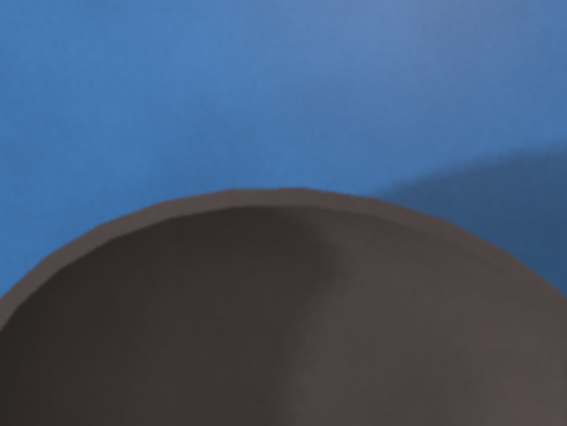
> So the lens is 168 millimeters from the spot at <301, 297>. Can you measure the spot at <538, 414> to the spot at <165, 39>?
104 millimeters
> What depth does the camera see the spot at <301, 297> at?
168 millimeters
